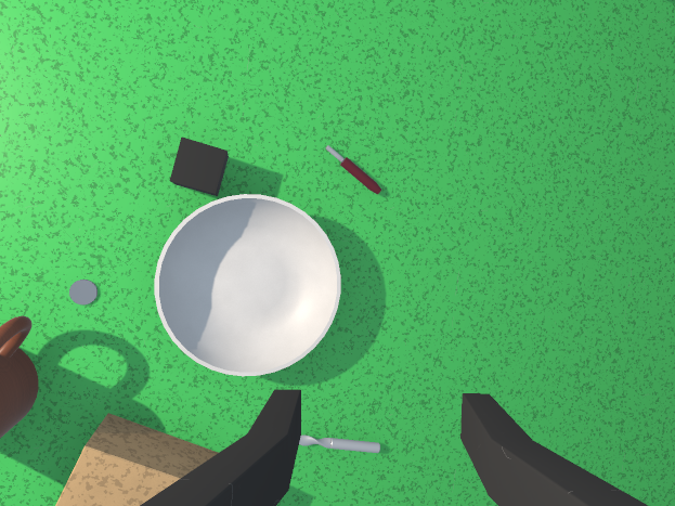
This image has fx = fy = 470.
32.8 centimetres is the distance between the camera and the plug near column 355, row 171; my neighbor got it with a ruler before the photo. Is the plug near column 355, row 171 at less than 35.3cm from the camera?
Yes
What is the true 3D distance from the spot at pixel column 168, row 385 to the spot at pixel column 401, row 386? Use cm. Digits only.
16.7
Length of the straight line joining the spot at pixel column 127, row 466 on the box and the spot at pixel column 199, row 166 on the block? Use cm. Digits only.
18.1
